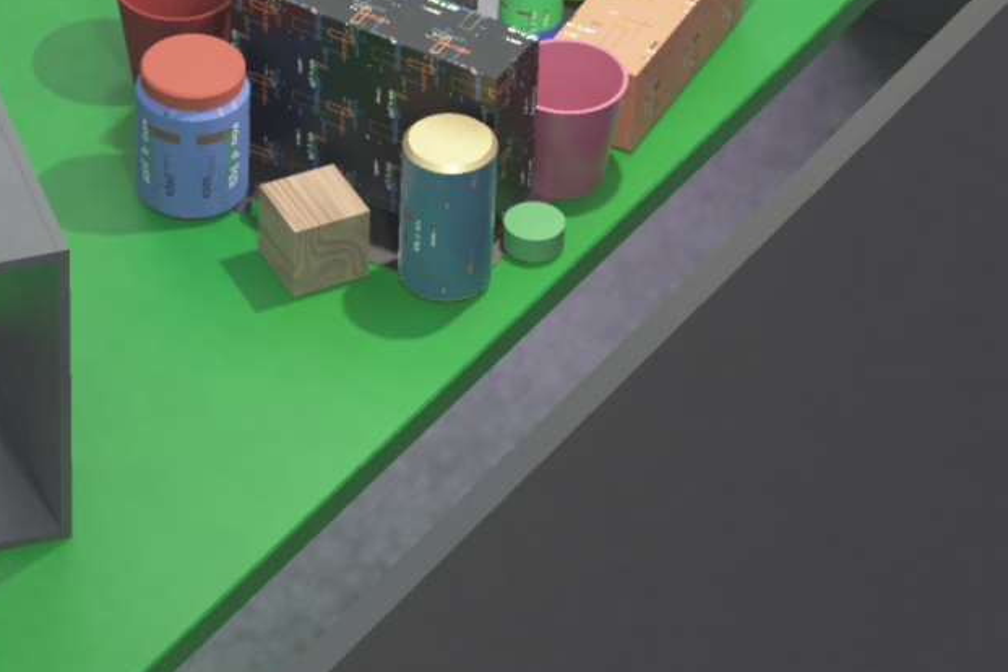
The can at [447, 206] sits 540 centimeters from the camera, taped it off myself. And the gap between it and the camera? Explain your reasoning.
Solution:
Depth = 540.0 cm (from the question)
No estimate is needed, so the answer is 540.0 cm.
